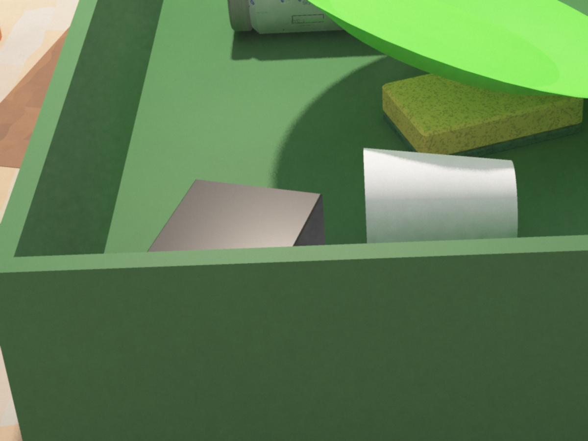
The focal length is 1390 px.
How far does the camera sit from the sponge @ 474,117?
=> The sponge @ 474,117 sits about 85.3 cm away.
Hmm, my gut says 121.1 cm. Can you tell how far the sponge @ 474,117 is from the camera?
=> Maybe 85.3 cm.
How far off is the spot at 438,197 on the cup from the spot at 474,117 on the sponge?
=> About 13.6 cm apart.
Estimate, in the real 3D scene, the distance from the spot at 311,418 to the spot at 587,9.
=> ~50.7 cm
